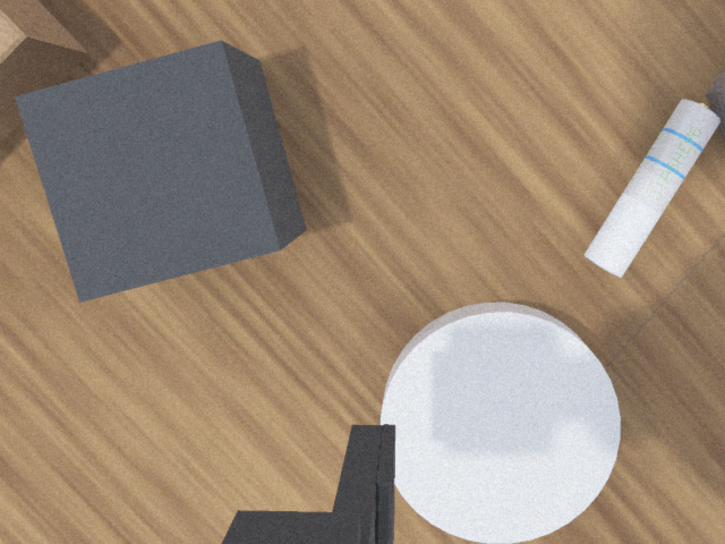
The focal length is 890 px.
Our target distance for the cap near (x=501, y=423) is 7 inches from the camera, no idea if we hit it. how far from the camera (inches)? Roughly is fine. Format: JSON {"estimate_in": 8}
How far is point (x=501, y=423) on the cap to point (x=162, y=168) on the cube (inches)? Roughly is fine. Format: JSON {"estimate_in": 4}
